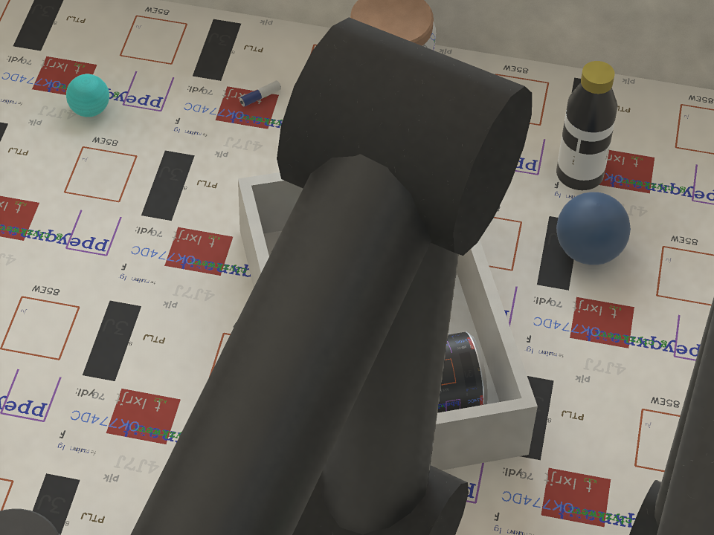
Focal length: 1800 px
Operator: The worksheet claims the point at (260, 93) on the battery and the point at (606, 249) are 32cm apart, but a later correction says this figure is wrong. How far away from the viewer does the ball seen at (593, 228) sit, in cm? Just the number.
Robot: 165.3
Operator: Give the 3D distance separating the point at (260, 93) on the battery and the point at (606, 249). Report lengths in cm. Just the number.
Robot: 39.7
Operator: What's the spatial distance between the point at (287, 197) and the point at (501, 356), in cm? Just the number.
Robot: 26.5
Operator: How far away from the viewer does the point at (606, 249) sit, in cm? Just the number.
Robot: 166
